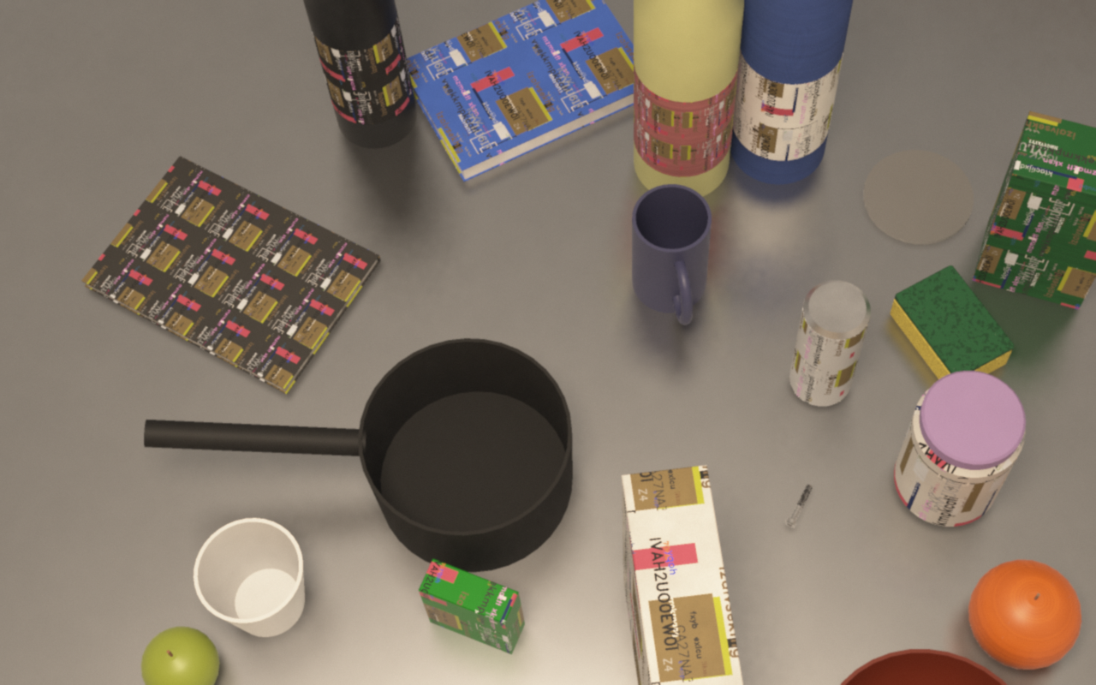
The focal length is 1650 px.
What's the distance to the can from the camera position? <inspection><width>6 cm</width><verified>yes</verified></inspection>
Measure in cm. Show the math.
True size = 6.0 cm (given)
Edge pixels: (797, 335), (860, 351)
Size in the image = sqrt((860 - 797)^2 + (351 - 335)^2) = 65 px
Depth = focal length * true size / size in the image = 1650 * 6.0 / 65 = 152.3 cm
